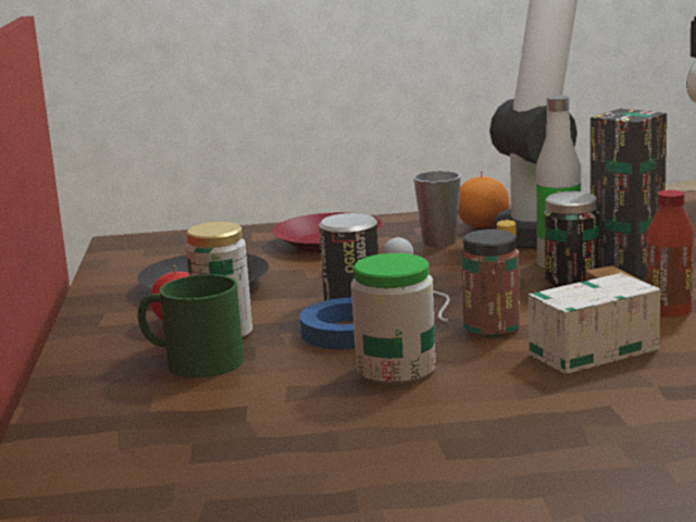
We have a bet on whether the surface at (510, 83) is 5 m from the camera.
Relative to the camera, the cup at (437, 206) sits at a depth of 1.76 m.
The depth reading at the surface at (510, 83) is 4.14 m.
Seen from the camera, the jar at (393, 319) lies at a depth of 1.28 m.
